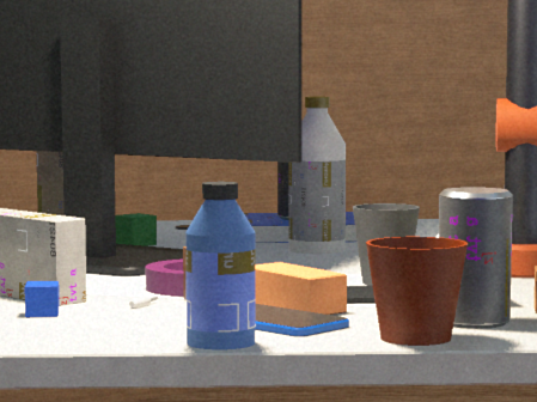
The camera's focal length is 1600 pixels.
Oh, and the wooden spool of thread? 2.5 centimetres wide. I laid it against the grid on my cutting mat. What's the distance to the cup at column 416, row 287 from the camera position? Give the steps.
Real size ≈ 7.2 cm
Endpoints: (373, 291), (458, 291)
Size in pixels = 458 - 373 = 85 px
Distance = focal length · real size / size in pixels = 1600 · 7.2 / 85 = 135.5 cm
